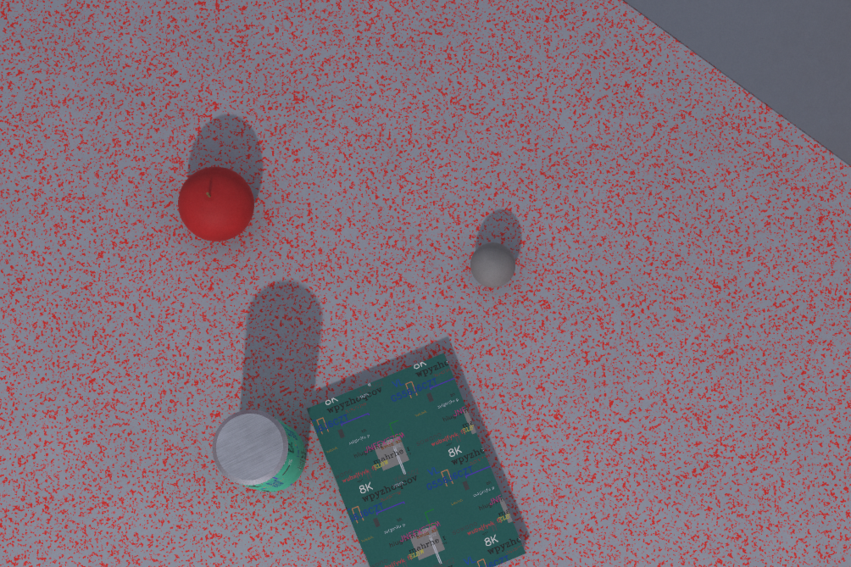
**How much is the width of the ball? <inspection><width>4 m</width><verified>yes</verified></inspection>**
I think there's been a mix-up: it looks like 4 cm, not 4 m.

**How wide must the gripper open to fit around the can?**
I'd put it at 6 cm.

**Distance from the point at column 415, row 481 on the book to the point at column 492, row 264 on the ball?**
~21 cm

